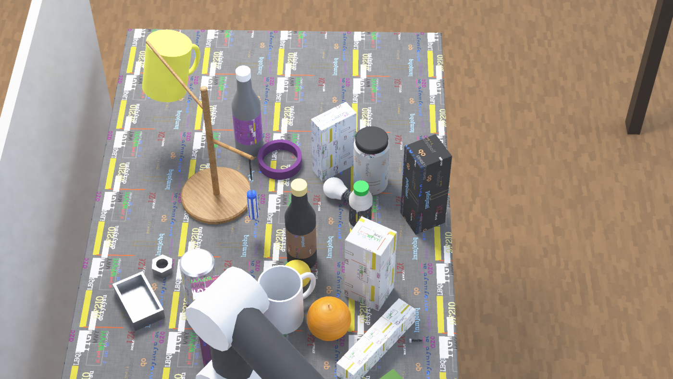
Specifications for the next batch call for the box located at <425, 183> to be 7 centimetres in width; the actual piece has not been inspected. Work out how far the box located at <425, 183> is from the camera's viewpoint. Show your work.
True size ≈ 9.2 cm
Opposite edges: (402, 183), (448, 185)
Size in the image = √((448 - 402)² + (185 - 183)²) = 46 px
Focal length ≈ 1220 px
Depth = focal length × true size / size in the image = 1220 × 9.2 / 46 = 244.0 cm
